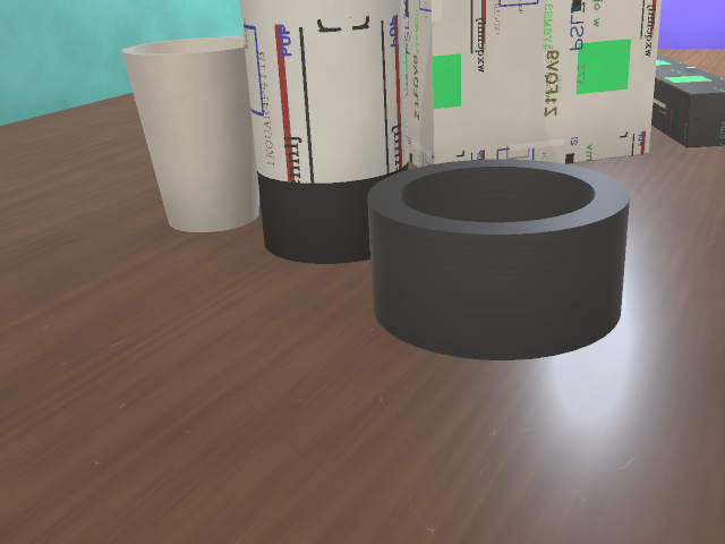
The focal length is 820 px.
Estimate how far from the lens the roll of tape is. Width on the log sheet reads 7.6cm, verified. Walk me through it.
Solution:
Real size ≈ 7.6 cm (as stated)
Opposite edges: (370, 259), (624, 259)
Size in pixels = 624 − 370 = 254 px
Distance = focal length × real size ÷ size in pixels = 820 × 7.6 ÷ 254 = 24.5 cm
